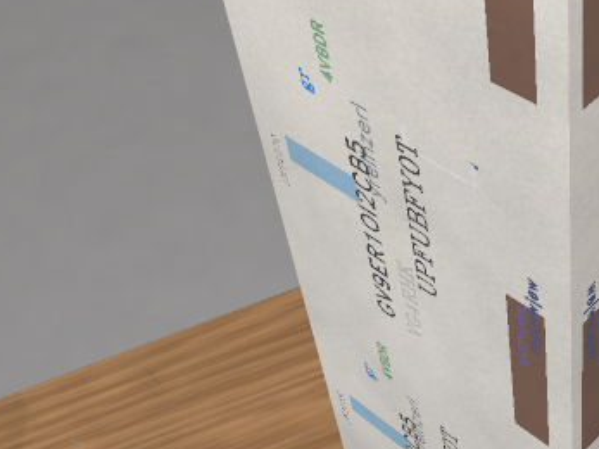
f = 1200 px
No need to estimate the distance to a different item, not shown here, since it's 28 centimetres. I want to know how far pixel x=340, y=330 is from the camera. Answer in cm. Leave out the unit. 24.7
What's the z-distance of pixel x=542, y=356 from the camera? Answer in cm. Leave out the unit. 18.8
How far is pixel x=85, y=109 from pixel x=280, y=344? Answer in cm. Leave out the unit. 135.4
